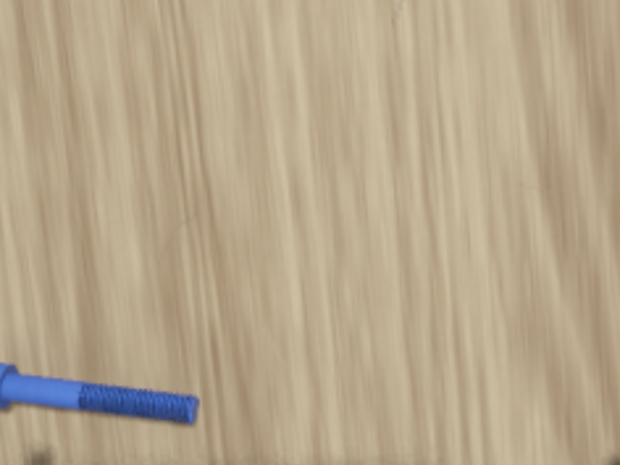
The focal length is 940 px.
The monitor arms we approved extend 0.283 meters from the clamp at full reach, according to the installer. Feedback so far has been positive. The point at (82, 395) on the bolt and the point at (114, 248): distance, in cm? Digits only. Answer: 2.6
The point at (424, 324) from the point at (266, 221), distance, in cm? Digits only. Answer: 3.2
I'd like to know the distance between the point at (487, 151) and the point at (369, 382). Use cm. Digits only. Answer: 4.5
